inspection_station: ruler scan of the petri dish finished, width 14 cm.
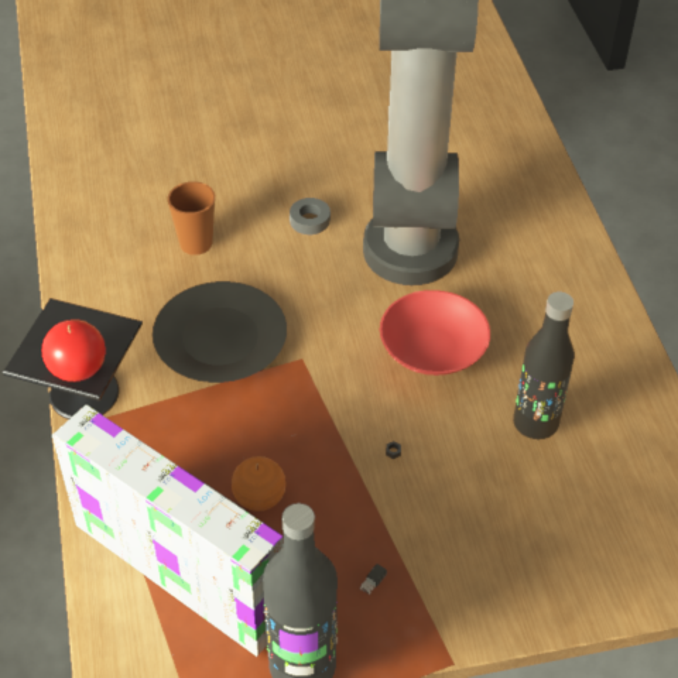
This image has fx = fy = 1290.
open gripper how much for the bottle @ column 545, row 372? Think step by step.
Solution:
Distance ≈ 156.6 cm
Opposite edges: (524, 360), (571, 370)
Apparent size = √((571 − 524)² + (370 − 360)²) = 48 px
True size = distance × apparent size ÷ focal length = 156.6 × 48 ÷ 1290 = 5.8 cm
